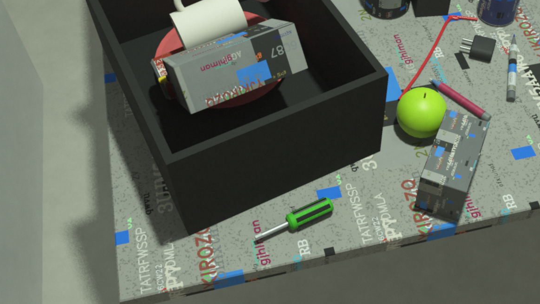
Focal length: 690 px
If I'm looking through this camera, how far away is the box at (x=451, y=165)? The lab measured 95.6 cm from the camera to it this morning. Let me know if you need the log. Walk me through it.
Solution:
Depth = 95.6 cm (your figure)
So the depth is 95.6 cm.
